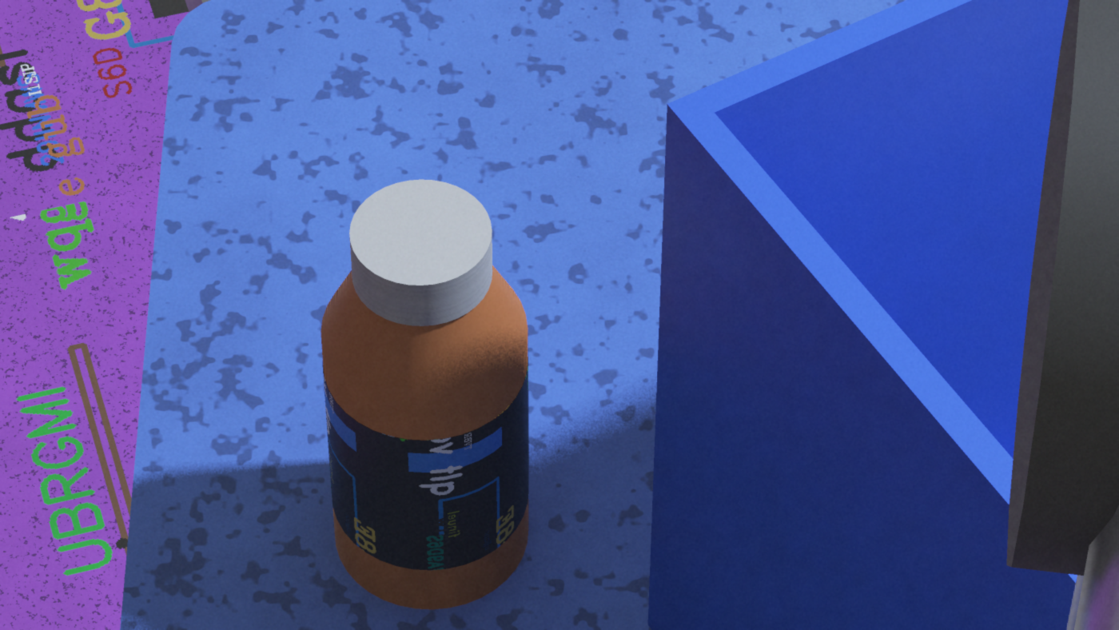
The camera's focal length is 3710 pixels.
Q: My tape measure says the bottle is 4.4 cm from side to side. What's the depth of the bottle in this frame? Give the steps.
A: Real size ≈ 4.4 cm (as stated)
Opposite edges: (325, 397), (527, 391)
Size in the image = √((527 - 325)² + (397 - 391)²) = 202 px
Depth = focal length · real size / size in the image = 3710 · 4.4 / 202 = 80.8 cm
